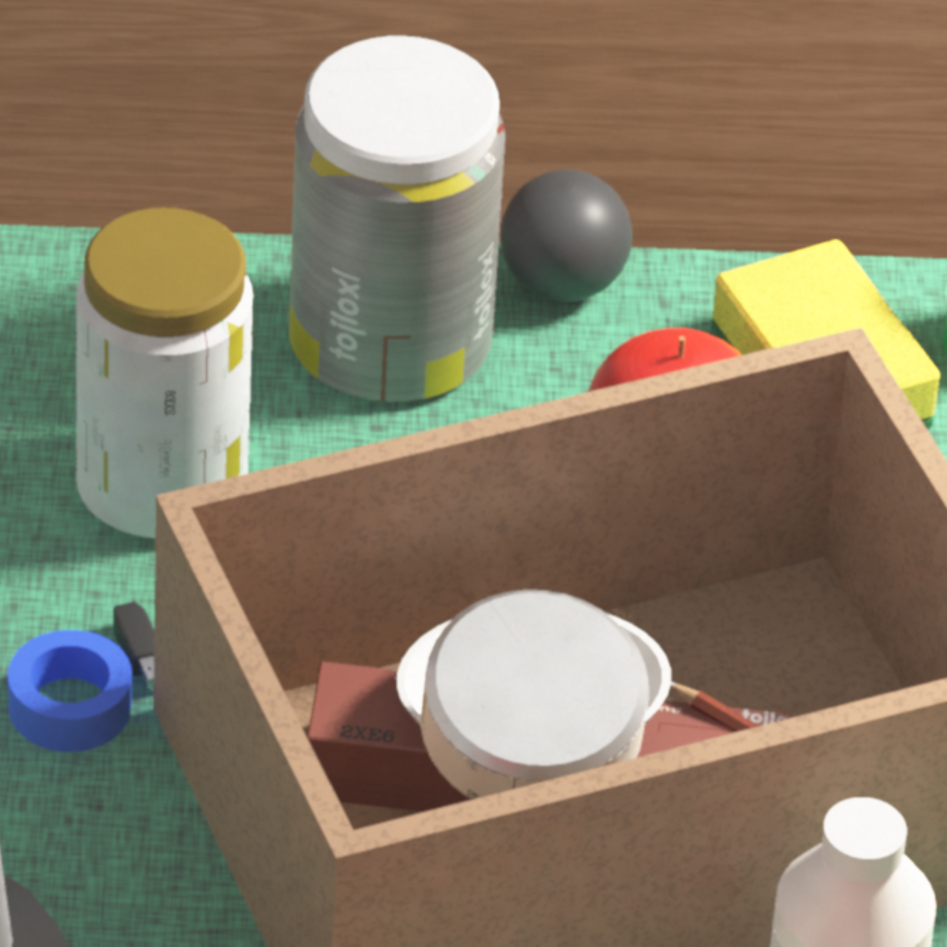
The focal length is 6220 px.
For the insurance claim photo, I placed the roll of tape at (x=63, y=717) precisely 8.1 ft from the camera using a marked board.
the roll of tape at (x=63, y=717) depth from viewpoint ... 8.1 ft.
